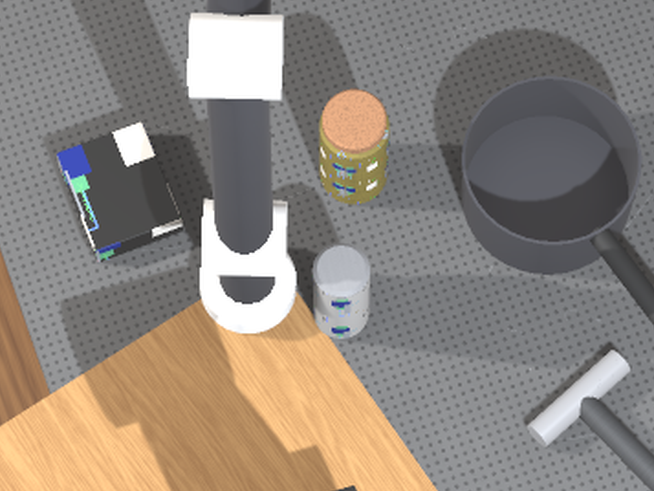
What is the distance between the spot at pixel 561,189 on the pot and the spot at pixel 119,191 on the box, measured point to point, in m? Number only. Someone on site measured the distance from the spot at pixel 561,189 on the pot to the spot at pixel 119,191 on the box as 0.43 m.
0.43
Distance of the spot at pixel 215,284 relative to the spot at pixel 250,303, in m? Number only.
0.04
